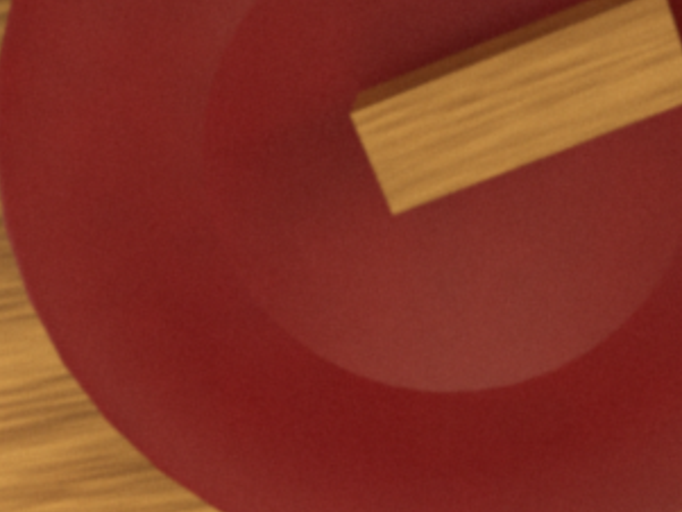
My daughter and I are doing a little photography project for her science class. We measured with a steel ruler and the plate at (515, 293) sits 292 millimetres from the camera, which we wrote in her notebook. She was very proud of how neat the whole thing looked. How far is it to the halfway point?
146 millimetres.

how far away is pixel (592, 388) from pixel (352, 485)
74 millimetres.

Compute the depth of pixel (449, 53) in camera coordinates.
272 millimetres.

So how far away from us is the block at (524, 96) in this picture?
246 millimetres.

